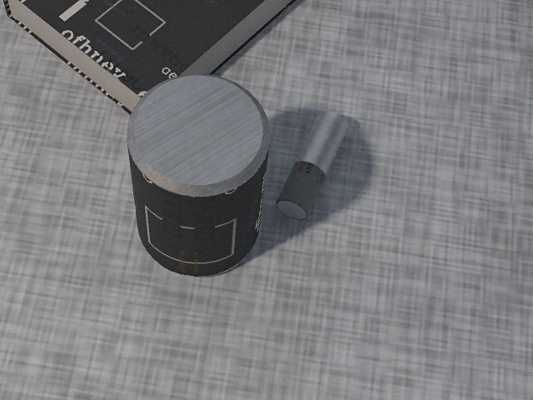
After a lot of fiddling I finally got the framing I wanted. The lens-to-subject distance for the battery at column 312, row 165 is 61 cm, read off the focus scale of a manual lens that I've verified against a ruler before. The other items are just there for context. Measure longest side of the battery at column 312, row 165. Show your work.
Depth: about 61.0 cm (from the question)
Opposite edges: (288, 216), (336, 113)
Size in pixels = sqrt((336 - 288)^2 + (216 - 113)^2) = 114 px
Focal length: about 1010 px
Physical size = depth * size in pixels / focal length = 61.0 * 114 / 1010 = 6.9 cm
